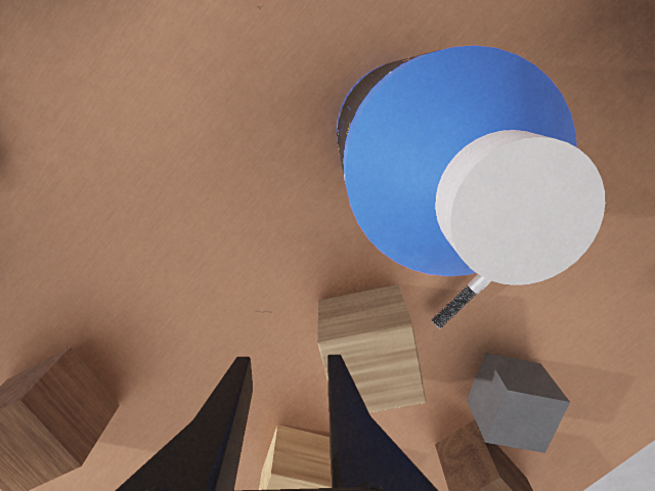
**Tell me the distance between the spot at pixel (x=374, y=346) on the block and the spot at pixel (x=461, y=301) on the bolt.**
0.062 meters

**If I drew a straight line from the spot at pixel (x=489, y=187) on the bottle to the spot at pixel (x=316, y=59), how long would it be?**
0.161 meters

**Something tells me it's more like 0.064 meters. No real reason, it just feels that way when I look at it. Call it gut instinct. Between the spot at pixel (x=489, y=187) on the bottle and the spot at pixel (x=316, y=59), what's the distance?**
0.161 meters

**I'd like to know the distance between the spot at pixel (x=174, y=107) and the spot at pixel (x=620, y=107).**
0.224 meters

